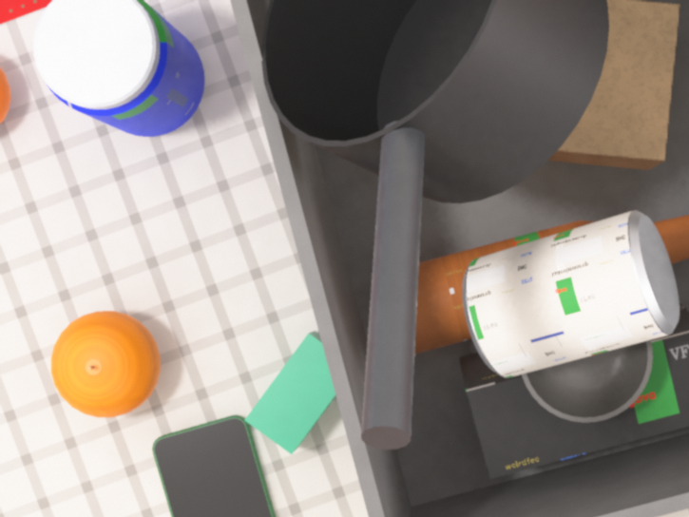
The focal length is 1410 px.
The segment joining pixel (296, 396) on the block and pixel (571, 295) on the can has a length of 10 inches.
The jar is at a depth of 33 inches.
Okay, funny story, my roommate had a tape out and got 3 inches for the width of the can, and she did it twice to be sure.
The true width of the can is 3 inches.
